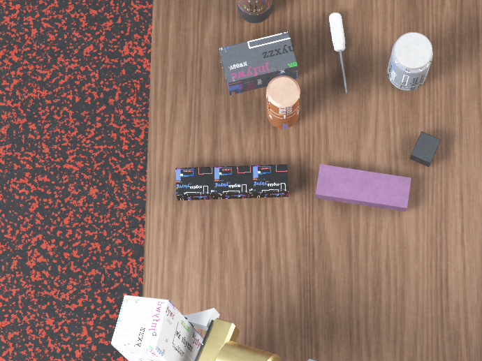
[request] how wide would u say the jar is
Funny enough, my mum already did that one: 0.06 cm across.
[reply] Roughly 0.06 metres. The 0.06 cm figure must have the wrong number or unit.
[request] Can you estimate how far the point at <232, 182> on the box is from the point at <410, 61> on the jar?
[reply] 0.35 metres
